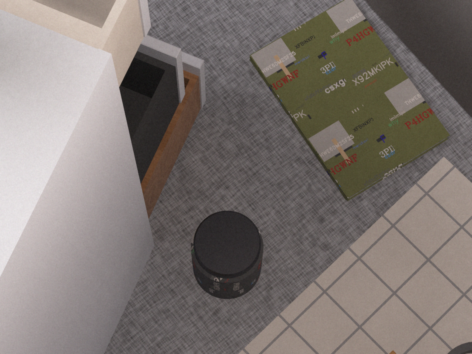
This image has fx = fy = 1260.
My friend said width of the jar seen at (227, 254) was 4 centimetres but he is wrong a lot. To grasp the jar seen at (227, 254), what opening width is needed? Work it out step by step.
Distance ~ 143.3 cm
Opposite edges: (191, 254), (262, 254)
Span in pixels = 262 - 191 = 71 px
Actual span = distance * span in pixels / focal length = 143.3 * 71 / 1260 = 8.1 cm
